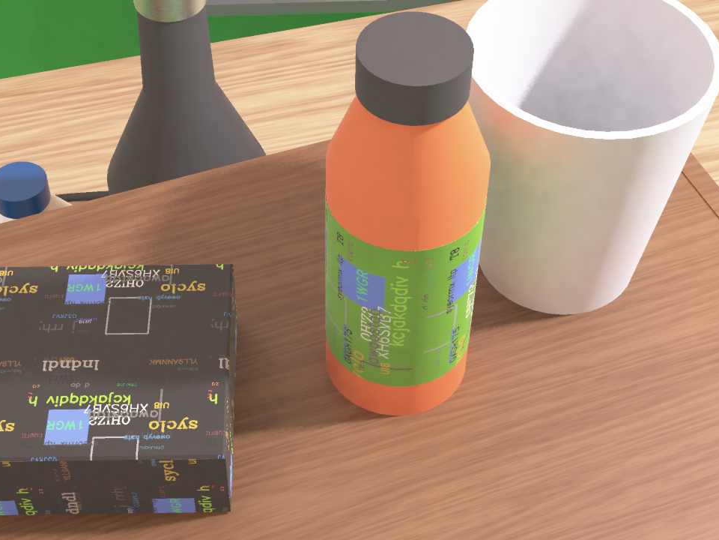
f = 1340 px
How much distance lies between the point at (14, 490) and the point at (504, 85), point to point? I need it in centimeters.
19.9 centimeters.
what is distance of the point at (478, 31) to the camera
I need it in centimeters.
40.9 centimeters.
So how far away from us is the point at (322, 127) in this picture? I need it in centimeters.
92.4 centimeters.
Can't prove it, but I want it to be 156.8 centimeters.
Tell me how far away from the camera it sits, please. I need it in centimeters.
92.4 centimeters.
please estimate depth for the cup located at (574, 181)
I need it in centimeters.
39 centimeters.
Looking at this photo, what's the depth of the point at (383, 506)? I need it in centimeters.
39.6 centimeters.
